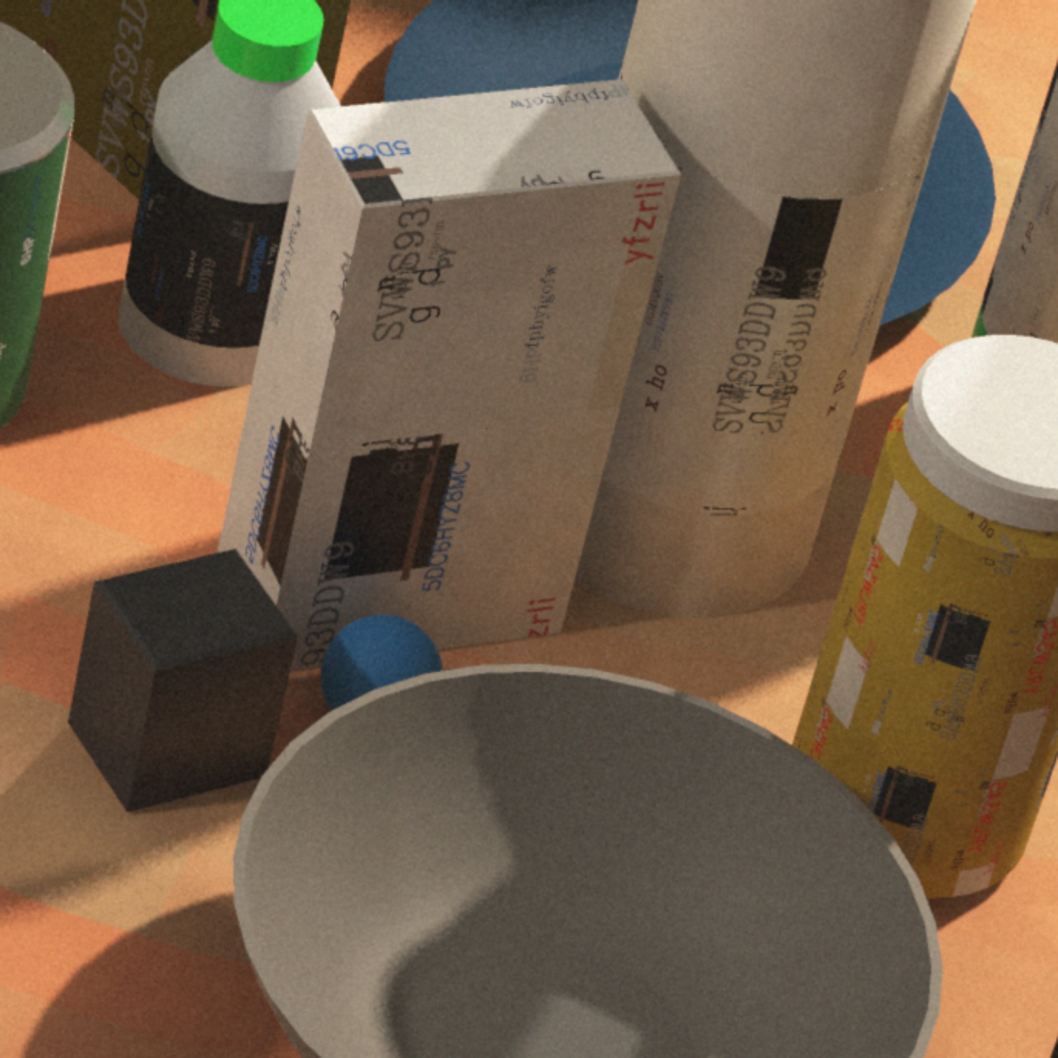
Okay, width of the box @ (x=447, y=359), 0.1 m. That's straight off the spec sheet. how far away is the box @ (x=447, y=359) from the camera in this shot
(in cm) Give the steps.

Physical size ≈ 10.0 cm (your figure)
Edge pixels: (263, 334), (618, 407)
Apparent size = √((618 - 263)² + (407 - 334)²) = 362 px
Focal length ≈ 5690 px
Distance from the camera = focal length · physical size / apparent size = 5690 · 10.0 / 362 = 157.2 cm
